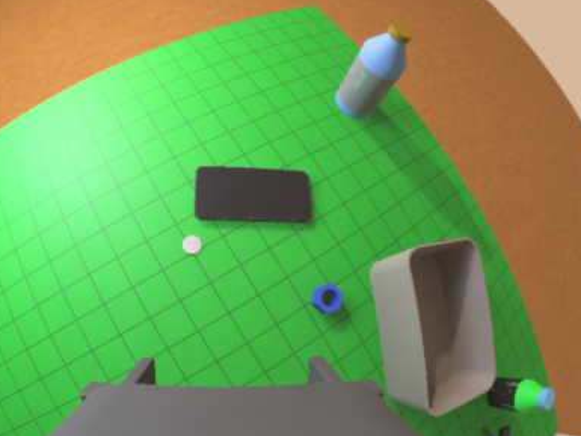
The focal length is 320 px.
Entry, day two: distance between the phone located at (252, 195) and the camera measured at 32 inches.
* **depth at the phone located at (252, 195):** 32 inches
